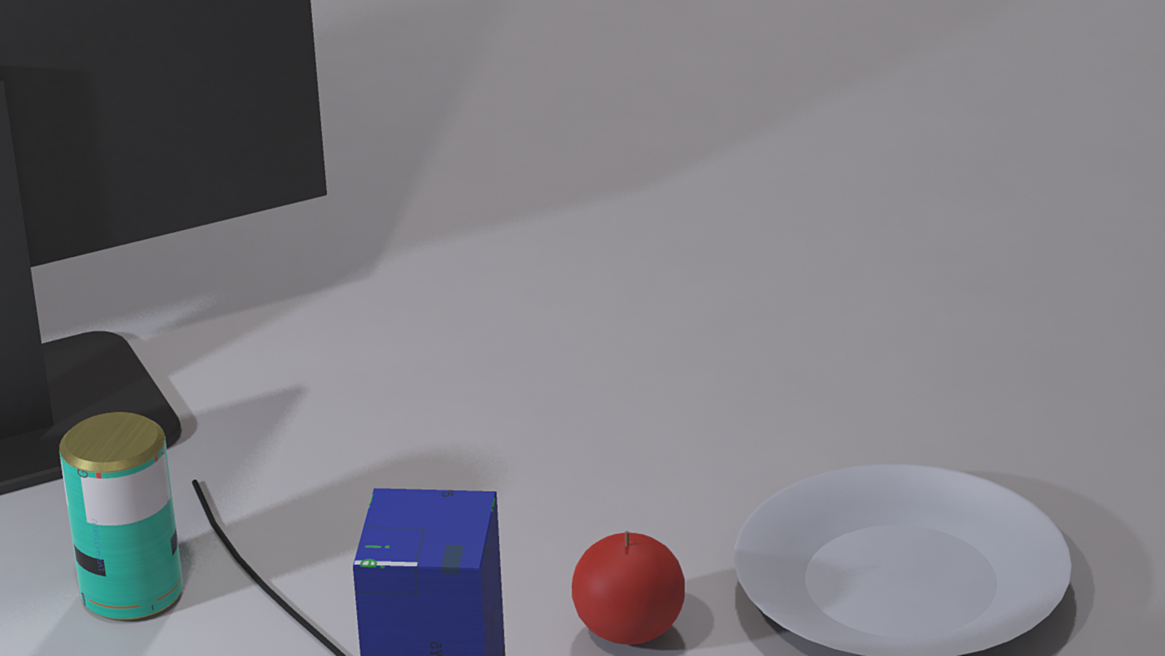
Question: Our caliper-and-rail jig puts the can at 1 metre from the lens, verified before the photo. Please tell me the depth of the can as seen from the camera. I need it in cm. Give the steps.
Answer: Depth ≈ 100.0 cm, as given
Answer: 100.0 cm
